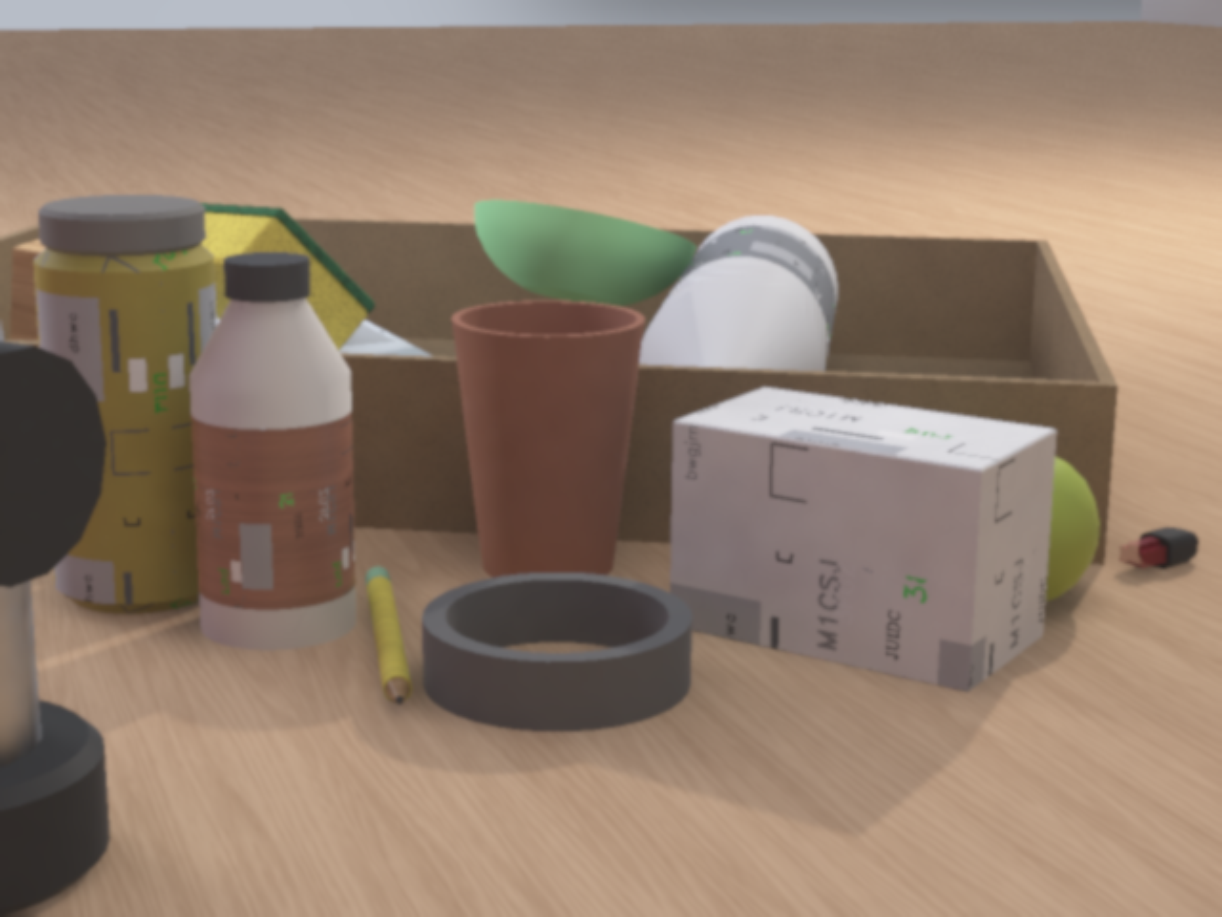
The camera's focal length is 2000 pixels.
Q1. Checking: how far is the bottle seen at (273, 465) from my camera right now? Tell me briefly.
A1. Depth: 69.6 cm.

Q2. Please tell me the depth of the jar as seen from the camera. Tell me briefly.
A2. It's about 72 cm away.

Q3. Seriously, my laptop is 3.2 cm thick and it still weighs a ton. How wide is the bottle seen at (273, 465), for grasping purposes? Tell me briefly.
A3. Roughly 5.5 cm.

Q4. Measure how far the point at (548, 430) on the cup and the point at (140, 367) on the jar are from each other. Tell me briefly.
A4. roughly 15.3 cm

